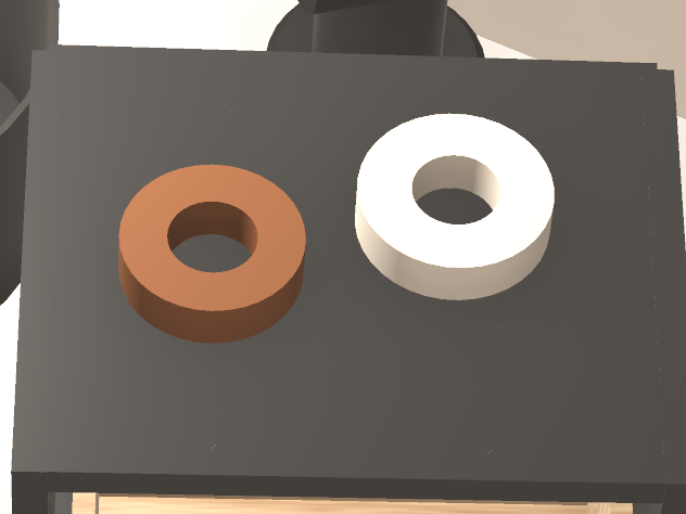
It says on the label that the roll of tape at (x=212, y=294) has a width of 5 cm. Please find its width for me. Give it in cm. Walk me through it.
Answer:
Actual size ≈ 5.0 cm (your figure)
Answer: 5.0 cm
